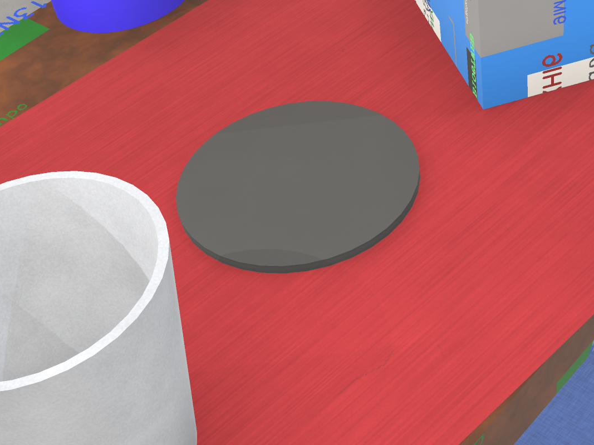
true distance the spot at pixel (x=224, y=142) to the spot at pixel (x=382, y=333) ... 12.7 cm
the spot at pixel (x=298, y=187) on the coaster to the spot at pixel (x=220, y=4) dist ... 16 cm
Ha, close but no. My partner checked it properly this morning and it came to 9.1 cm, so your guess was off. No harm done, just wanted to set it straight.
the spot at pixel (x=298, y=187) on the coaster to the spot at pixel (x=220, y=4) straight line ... 9.1 cm
